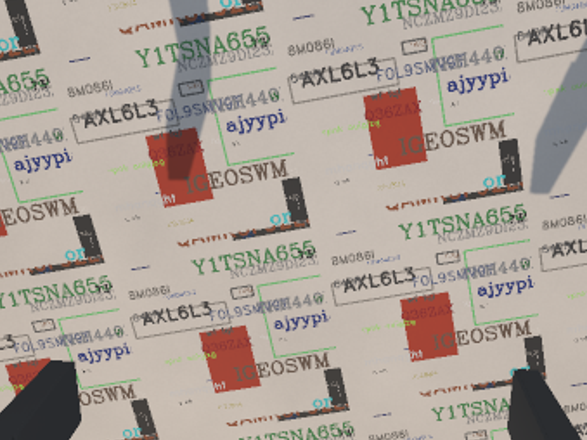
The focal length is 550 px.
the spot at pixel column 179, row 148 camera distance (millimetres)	153
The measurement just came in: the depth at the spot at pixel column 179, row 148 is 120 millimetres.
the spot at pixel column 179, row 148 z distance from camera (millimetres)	120
